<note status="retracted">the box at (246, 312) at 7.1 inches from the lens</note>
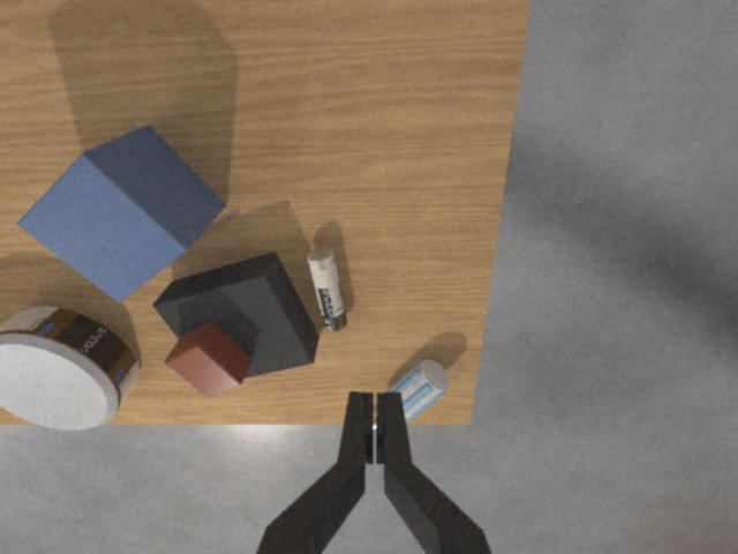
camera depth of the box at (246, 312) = 8.5 inches
